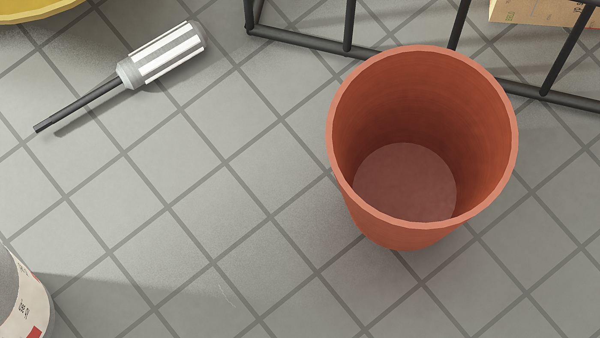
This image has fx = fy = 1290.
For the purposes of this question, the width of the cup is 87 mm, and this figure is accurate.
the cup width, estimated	87 mm.
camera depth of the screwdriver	676 mm.
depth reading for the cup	676 mm.
